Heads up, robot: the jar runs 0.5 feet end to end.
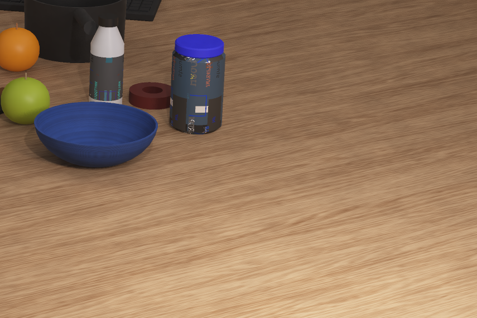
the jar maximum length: 0.5 feet
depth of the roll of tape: 10.1 feet
